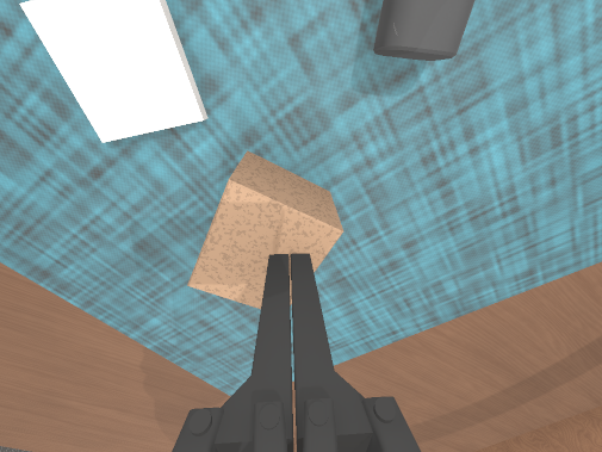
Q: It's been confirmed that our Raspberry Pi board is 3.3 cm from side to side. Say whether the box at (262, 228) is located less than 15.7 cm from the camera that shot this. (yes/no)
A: yes
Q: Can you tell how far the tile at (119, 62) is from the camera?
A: Maybe 10.6 cm.
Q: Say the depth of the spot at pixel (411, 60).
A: That's 11.6 cm.
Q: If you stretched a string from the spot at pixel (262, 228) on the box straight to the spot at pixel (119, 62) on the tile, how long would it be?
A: It comes to 9.6 cm.
